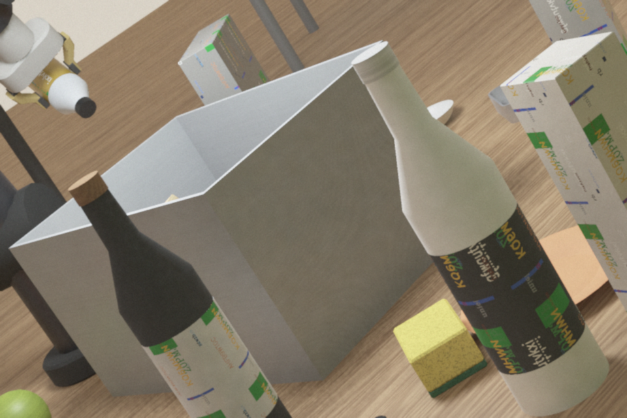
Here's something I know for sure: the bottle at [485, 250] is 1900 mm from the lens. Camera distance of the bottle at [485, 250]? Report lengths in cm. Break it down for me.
Depth ≈ 190.0 cm (from the question)
So the depth is 190.0 cm.
